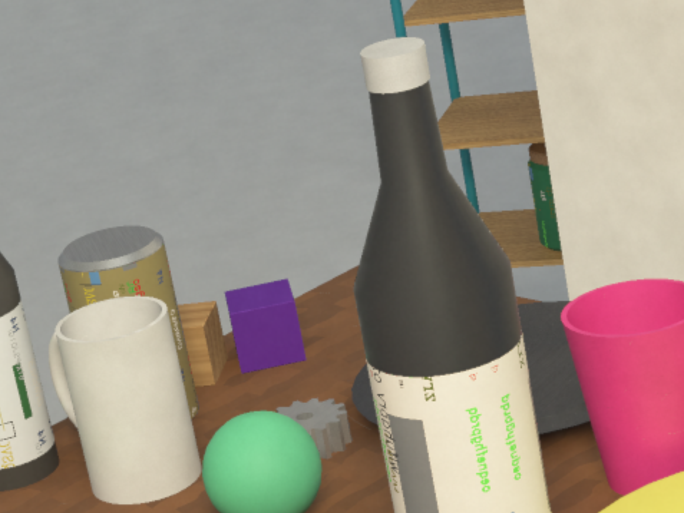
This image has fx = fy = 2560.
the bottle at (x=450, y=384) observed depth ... 122 centimeters
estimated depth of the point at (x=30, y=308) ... 415 centimeters
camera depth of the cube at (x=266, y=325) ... 164 centimeters
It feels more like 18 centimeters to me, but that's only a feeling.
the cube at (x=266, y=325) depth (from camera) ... 164 centimeters
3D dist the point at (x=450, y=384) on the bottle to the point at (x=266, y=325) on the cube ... 44 centimeters
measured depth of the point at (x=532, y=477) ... 125 centimeters
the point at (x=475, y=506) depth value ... 124 centimeters
